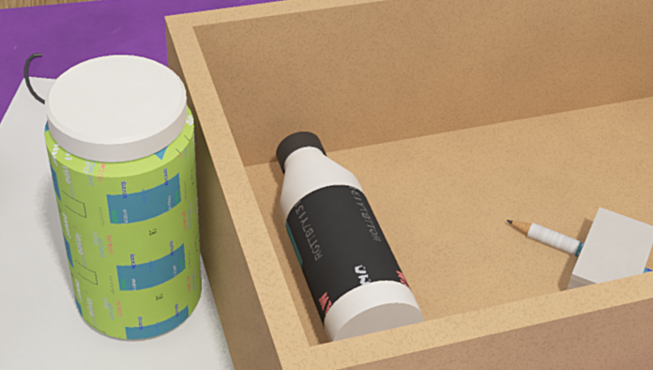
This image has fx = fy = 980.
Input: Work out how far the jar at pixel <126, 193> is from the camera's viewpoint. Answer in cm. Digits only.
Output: 46.2
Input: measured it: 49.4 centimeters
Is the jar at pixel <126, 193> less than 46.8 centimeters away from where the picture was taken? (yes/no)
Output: no
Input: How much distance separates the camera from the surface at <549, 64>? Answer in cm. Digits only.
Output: 71.6
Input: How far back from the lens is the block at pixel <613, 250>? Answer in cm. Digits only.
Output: 61.9
